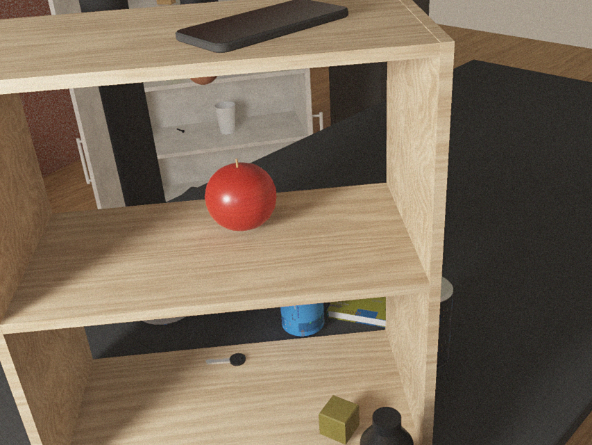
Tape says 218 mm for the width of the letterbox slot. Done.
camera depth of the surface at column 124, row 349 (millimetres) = 1016
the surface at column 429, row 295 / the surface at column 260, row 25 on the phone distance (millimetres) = 312
